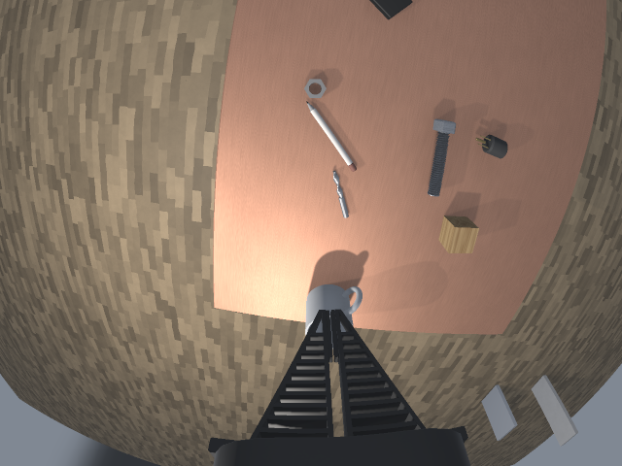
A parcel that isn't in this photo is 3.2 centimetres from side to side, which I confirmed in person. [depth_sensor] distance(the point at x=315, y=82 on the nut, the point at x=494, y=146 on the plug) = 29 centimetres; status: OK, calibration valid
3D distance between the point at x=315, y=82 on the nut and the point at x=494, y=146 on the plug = 29 centimetres
